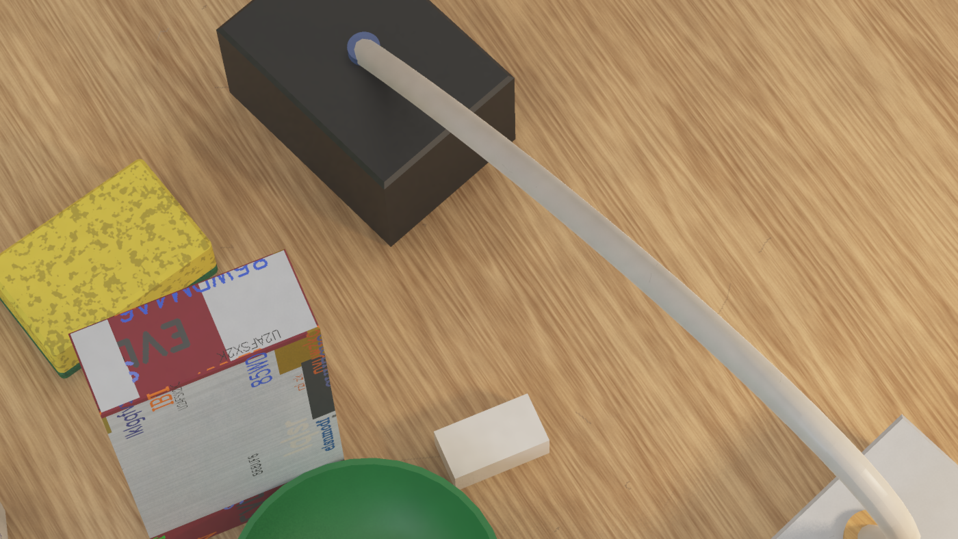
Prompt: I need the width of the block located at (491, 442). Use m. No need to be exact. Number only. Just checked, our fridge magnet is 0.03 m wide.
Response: 0.03

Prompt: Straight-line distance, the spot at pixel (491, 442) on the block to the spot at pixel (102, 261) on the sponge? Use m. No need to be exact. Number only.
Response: 0.2

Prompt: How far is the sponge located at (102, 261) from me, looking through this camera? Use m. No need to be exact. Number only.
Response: 1.27

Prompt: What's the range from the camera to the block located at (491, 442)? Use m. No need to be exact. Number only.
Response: 1.24

